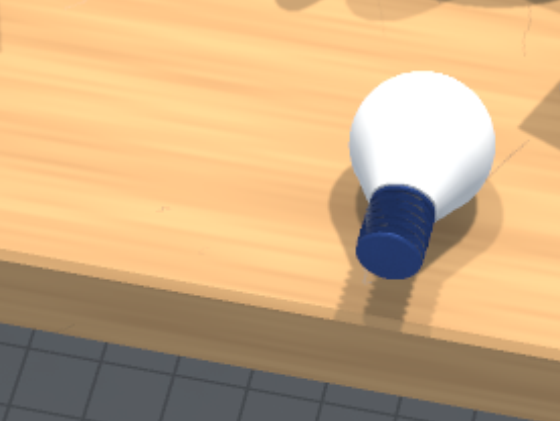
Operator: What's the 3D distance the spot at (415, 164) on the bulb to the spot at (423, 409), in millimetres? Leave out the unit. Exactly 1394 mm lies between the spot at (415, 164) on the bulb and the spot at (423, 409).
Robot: 1394
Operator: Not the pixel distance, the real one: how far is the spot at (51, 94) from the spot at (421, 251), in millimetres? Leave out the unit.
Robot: 154
